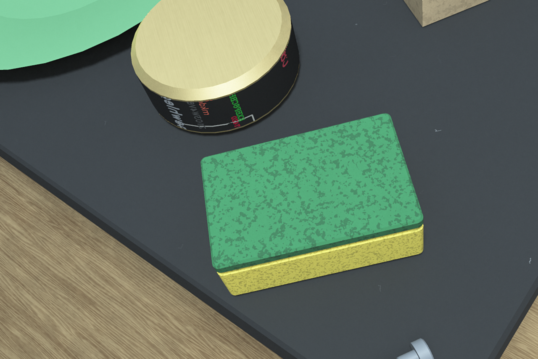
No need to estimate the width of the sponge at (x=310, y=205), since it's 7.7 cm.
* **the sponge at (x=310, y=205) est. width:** 7.7 cm
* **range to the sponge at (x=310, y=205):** 24.3 cm
